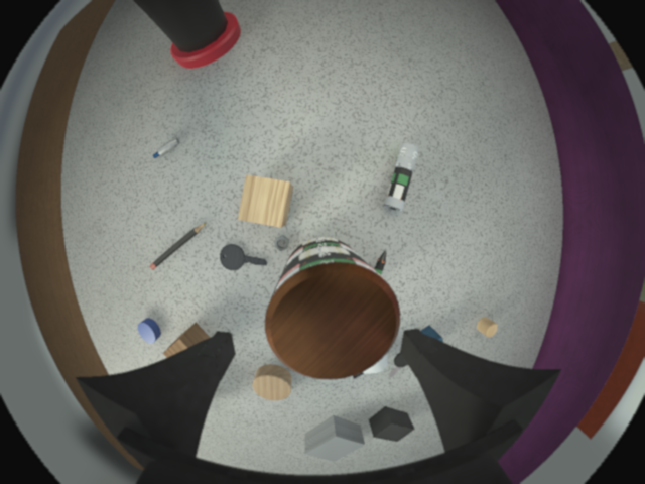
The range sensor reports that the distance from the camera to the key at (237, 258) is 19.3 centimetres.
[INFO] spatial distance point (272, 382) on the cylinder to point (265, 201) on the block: 18.1 centimetres
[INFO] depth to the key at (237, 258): 19.3 centimetres
